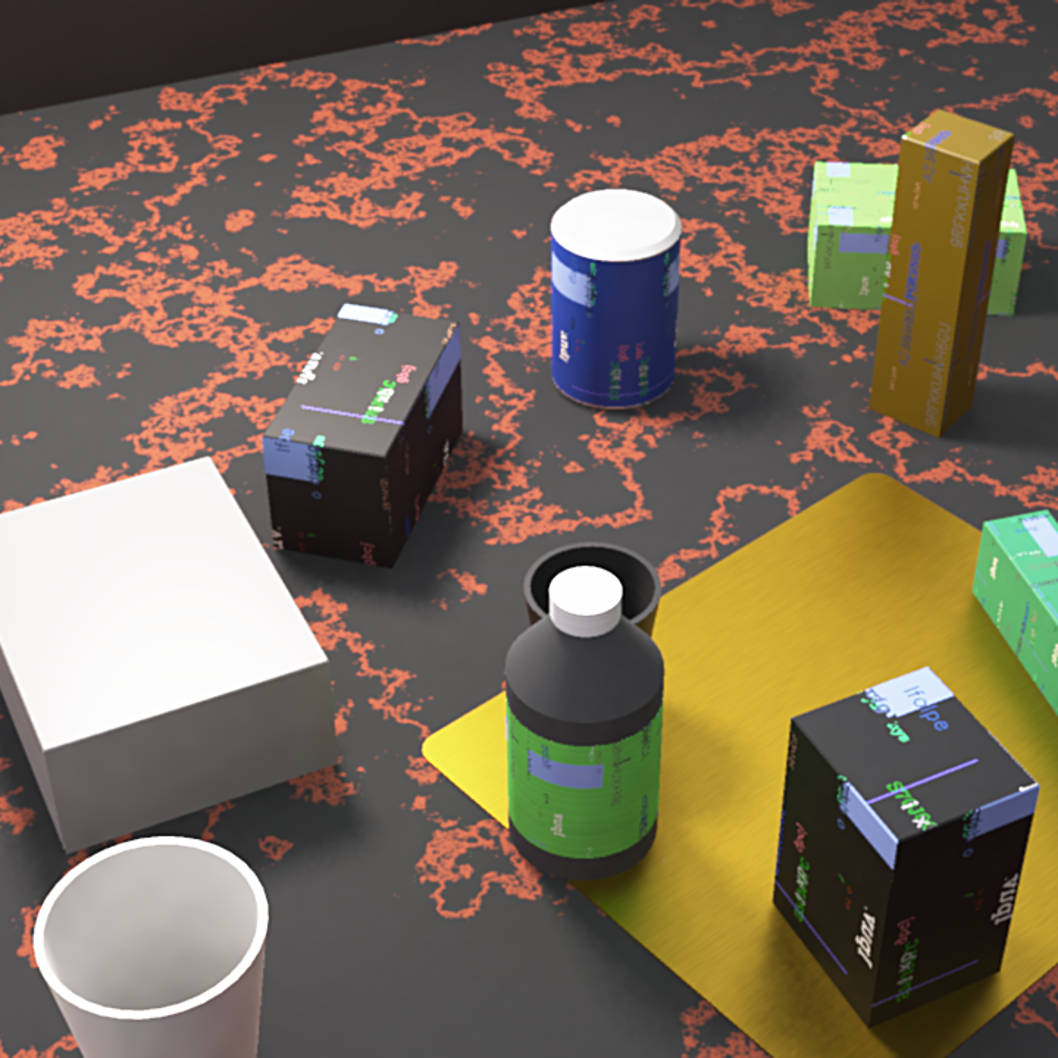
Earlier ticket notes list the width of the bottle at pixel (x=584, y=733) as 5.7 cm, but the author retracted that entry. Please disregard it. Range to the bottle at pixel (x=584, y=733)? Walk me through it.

Physical span ≈ 6.8 cm
Edge pixels: (506, 723), (661, 723)
Span in pixels = 661 - 506 = 155 px
Focal length ≈ 2070 px
Depth = focal length · physical span / span in pixels = 2070 · 6.8 / 155 = 90.8 cm
